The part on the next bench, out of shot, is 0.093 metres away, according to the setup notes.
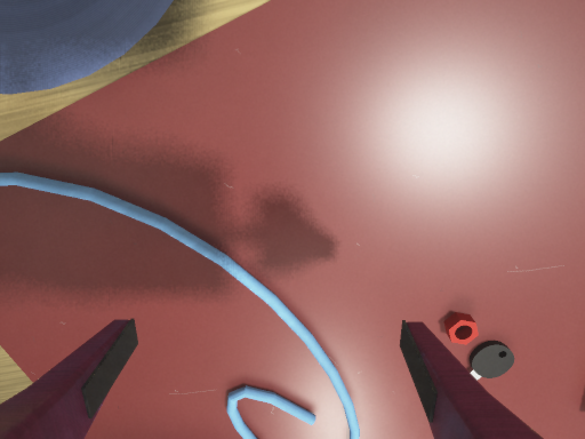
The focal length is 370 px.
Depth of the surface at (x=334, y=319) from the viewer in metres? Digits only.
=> 0.183
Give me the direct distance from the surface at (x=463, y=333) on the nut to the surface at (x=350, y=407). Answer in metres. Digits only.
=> 0.07
